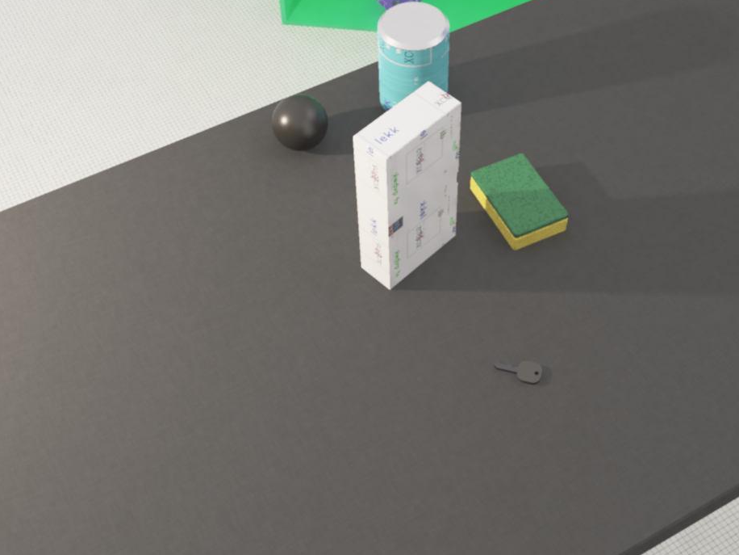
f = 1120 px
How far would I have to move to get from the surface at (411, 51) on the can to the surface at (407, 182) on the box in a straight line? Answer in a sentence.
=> Going straight from the surface at (411, 51) on the can to the surface at (407, 182) on the box covers 20.5 centimetres.
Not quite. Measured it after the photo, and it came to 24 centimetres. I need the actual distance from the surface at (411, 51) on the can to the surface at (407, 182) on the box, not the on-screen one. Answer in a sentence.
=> Going straight from the surface at (411, 51) on the can to the surface at (407, 182) on the box covers 24 centimetres.
